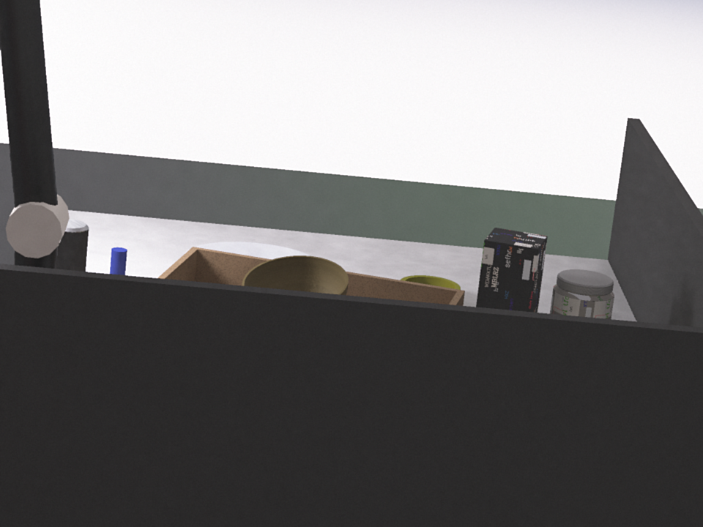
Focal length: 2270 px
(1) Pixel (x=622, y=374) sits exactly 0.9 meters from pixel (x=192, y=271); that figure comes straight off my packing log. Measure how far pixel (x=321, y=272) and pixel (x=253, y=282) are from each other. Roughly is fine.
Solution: 0.1 meters
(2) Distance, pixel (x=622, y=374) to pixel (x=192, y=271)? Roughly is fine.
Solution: 0.9 meters
